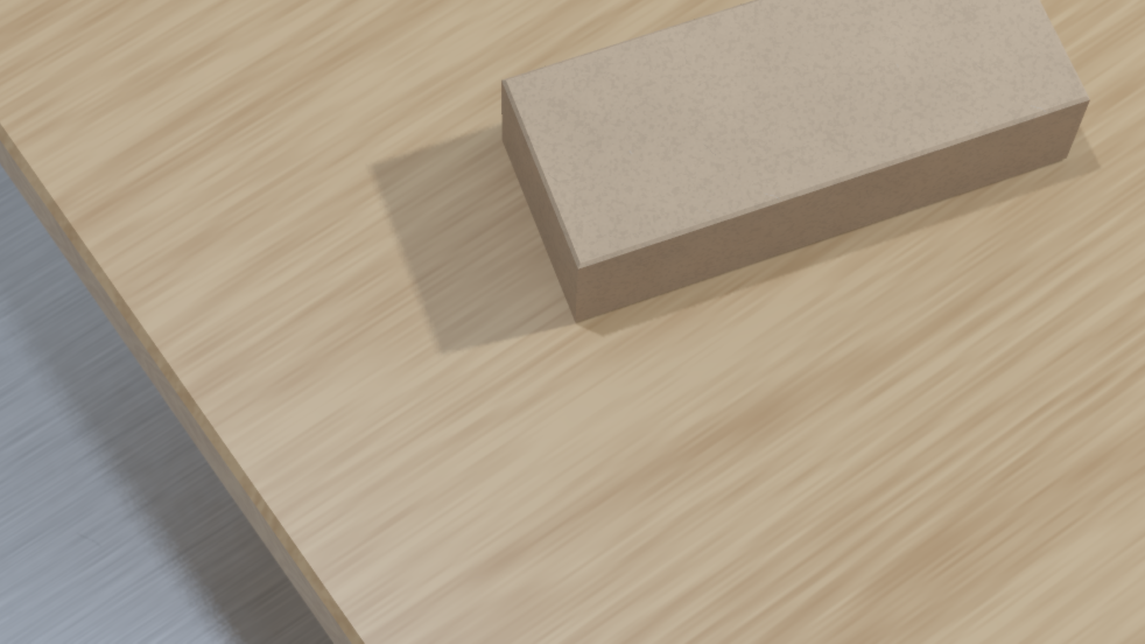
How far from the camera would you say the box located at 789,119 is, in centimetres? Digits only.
60.2

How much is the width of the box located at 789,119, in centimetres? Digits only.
5.5

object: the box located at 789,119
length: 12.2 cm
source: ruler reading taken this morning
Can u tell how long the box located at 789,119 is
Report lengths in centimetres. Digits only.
12.2

